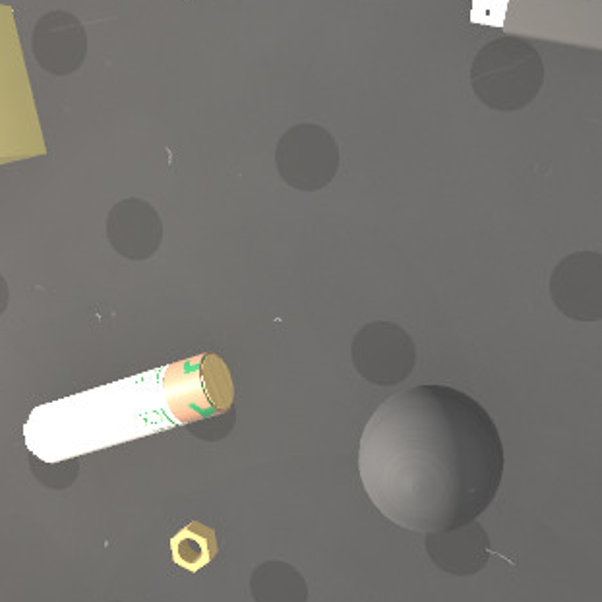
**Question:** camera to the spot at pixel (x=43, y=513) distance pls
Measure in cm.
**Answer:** 23.5 cm

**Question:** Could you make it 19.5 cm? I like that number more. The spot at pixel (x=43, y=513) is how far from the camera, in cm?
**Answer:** 23.5 cm

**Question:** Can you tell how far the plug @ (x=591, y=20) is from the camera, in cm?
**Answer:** 16.1 cm

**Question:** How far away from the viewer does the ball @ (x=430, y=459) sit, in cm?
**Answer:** 16.5 cm

